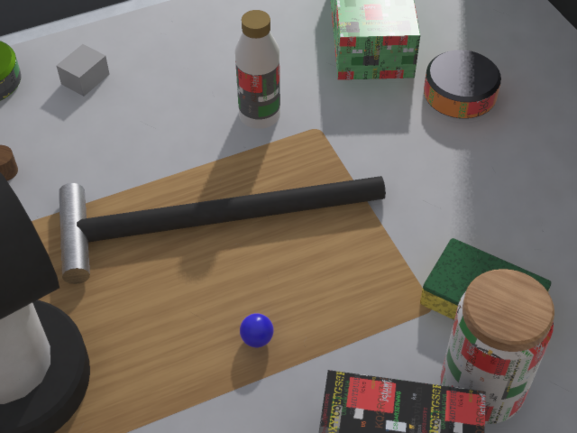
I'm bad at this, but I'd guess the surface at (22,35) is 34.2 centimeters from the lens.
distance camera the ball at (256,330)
85.5 centimeters
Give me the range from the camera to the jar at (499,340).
72.2 centimeters
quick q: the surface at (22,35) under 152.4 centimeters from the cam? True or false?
false
